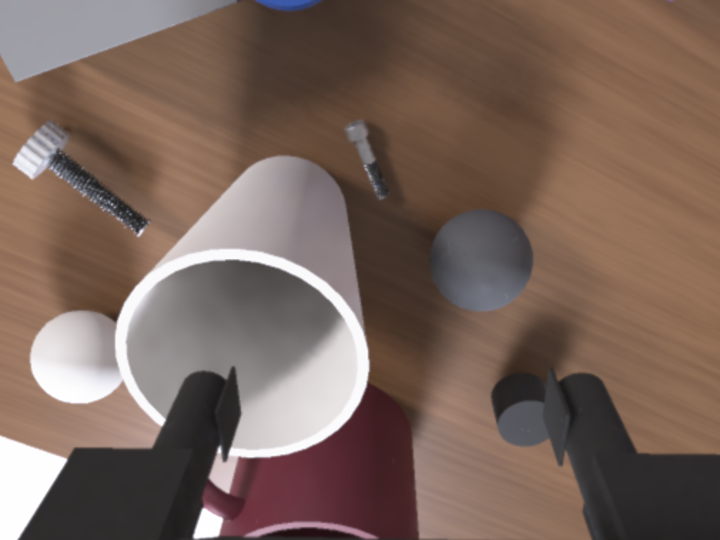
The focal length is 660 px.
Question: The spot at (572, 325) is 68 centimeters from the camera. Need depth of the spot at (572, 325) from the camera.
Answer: The range from the camera to the spot at (572, 325) is 68 centimeters.

